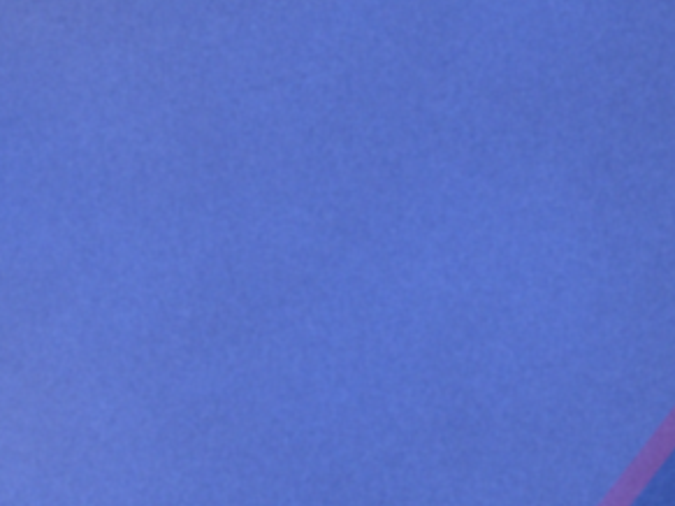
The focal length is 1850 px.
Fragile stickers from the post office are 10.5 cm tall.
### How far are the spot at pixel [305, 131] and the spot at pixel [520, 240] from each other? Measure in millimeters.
I get 28mm.

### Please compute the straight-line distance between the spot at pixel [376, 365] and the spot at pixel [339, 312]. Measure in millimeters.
roughly 7mm

